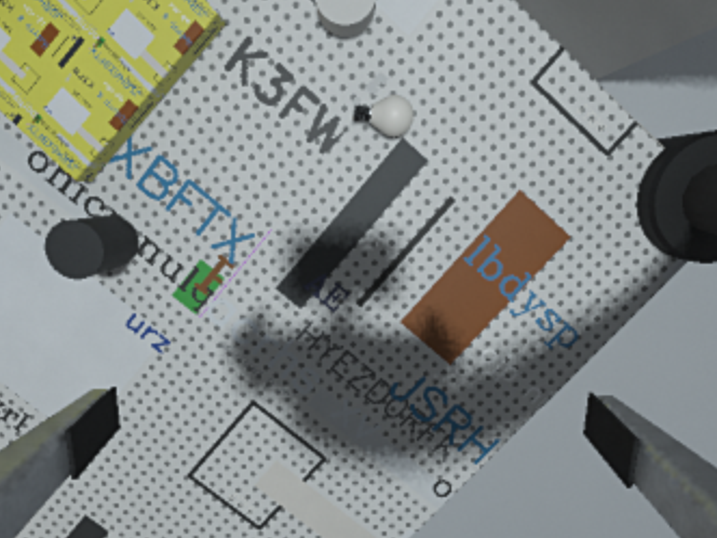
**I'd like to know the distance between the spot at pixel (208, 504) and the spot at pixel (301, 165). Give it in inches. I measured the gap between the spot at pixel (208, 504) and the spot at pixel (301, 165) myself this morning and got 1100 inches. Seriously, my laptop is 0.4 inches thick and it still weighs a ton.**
About 11.1 inches, going by the photo. Is 1100 inches a typo?

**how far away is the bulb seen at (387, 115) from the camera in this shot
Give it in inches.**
15.1 inches

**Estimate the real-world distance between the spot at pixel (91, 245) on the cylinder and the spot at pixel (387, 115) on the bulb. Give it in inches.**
8.2 inches

